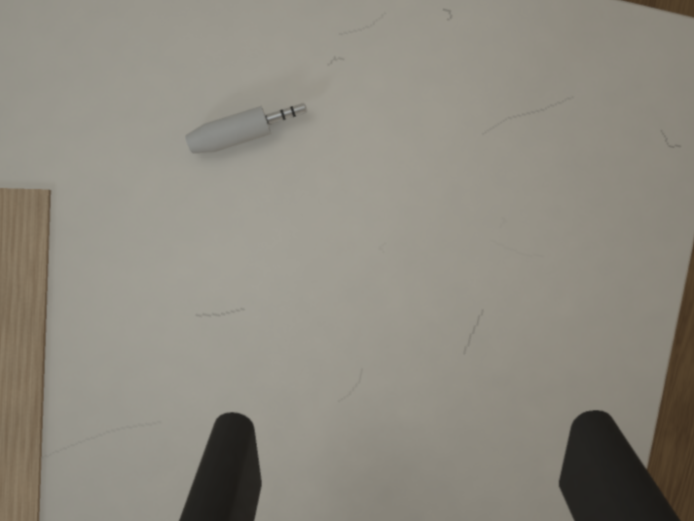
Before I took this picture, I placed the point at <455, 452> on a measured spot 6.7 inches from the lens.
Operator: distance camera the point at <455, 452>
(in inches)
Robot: 6.7
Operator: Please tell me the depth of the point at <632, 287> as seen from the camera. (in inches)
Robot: 6.8
